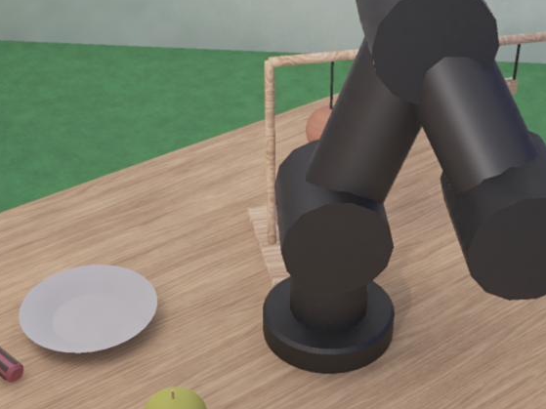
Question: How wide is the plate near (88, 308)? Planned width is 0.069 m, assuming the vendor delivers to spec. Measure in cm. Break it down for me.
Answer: Distance ≈ 106.1 cm
Edge pixels: (20, 320), (157, 297)
Size in pixels = √((157 - 20)² + (320 - 297)²) = 139 px
Focal length ≈ 970 px
True size = distance · size in pixels / focal length = 106.1 · 139 / 970 = 15.2 cm
